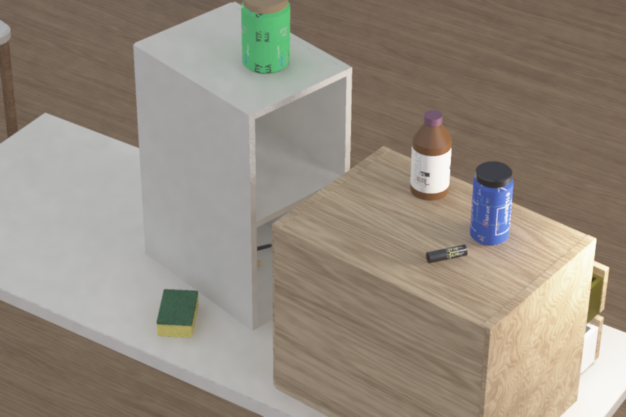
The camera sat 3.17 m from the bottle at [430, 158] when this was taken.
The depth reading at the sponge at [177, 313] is 3.48 m.
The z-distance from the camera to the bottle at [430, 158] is 3.17 m.
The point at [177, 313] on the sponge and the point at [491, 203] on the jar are 0.72 m apart.
